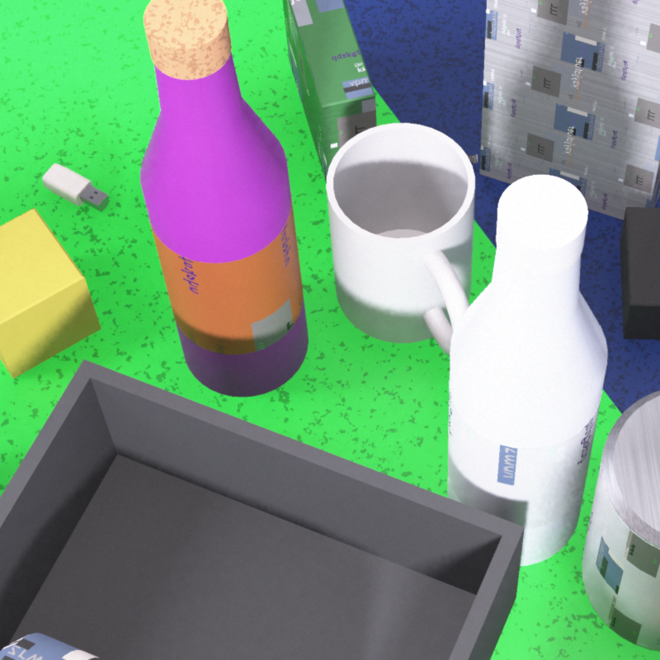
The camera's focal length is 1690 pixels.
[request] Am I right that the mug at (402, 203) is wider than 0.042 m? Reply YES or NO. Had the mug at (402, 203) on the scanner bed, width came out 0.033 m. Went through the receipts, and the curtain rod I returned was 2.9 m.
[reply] NO
